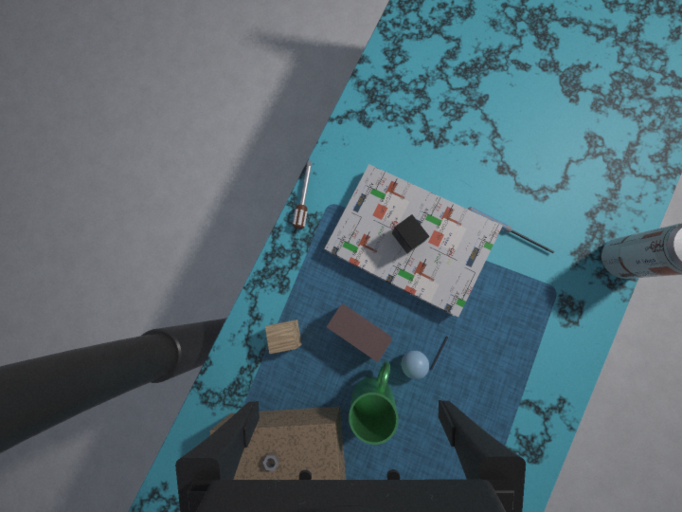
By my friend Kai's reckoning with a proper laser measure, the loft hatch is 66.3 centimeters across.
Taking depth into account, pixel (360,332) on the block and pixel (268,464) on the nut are 22.3 centimeters apart.
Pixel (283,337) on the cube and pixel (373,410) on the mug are 18.7 centimeters apart.
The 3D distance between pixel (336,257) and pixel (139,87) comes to 140.7 centimeters.
